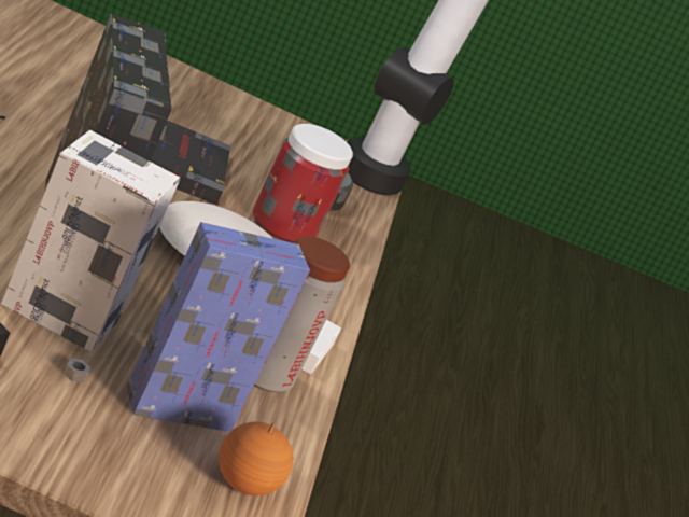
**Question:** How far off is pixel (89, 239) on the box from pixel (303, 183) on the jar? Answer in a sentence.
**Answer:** It comes to 39 cm.

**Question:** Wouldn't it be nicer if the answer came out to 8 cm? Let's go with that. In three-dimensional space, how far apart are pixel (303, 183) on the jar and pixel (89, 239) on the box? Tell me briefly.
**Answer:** Roughly 39 cm in a straight line.

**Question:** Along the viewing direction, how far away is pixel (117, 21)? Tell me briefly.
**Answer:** Estimated at 164 cm.

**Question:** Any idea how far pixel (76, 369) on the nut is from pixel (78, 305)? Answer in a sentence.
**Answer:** It comes to 7 cm.

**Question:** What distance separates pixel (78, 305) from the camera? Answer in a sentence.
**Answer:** It's about 149 cm away.

